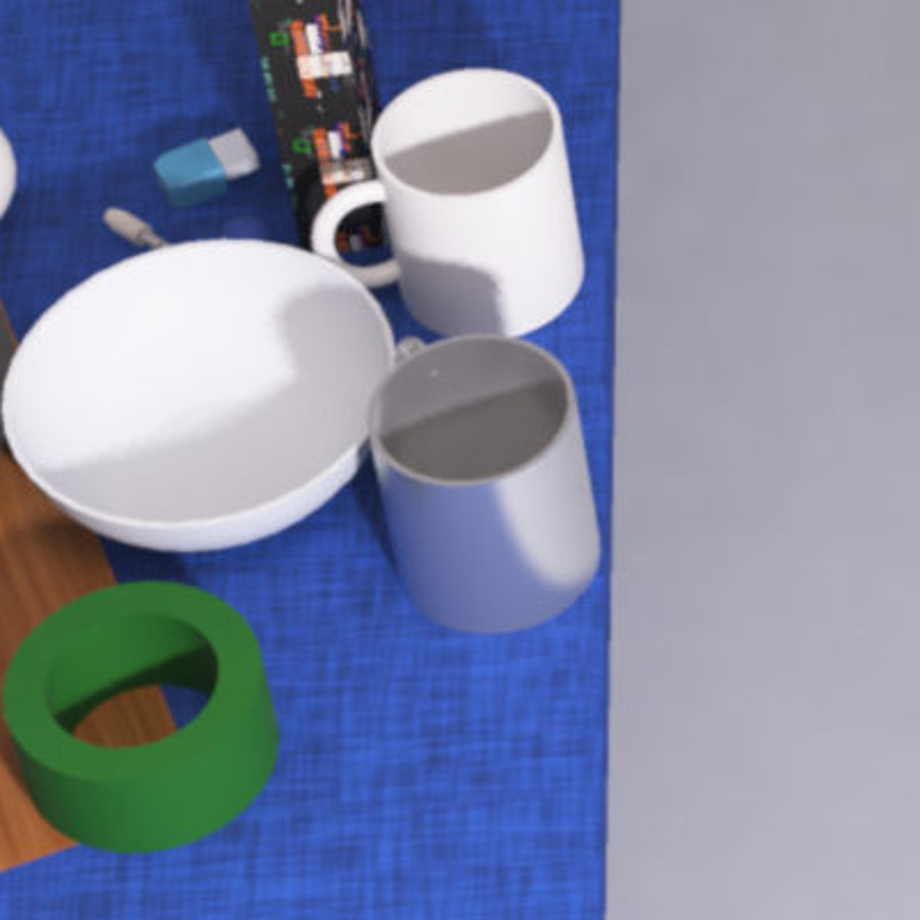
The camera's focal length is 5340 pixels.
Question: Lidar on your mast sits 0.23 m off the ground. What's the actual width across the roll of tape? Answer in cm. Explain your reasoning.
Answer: Depth: about 227.7 cm
Opposite edges: (16, 754), (266, 679)
Apparent size = sqrt((266 - 16)^2 + (754 - 679)^2) = 261 px
True size = depth * apparent size / focal length = 227.7 * 261 / 5340 = 11.1 cm
